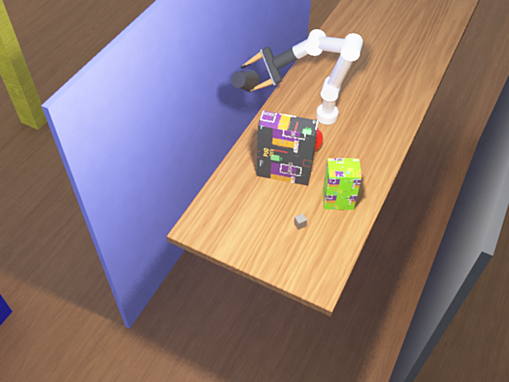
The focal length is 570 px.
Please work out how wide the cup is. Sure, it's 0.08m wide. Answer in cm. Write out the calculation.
Actual span ≈ 8.0 cm (from the question)
No estimate is needed, so the answer is 8.0 cm.
